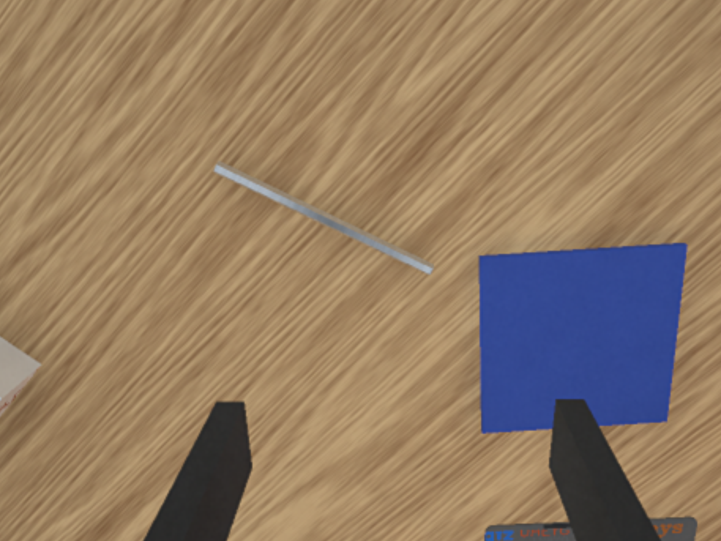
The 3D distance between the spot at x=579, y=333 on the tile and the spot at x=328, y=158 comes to 105 mm.
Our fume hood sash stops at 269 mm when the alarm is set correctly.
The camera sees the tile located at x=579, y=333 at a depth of 193 mm.
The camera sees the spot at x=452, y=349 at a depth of 200 mm.
